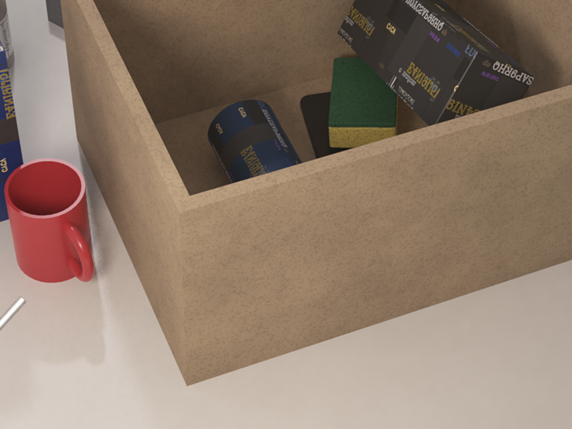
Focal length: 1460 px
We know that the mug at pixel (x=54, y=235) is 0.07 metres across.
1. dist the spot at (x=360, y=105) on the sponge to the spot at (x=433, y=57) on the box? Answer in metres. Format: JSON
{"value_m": 0.15}
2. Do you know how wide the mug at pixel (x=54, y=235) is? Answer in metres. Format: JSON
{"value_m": 0.07}
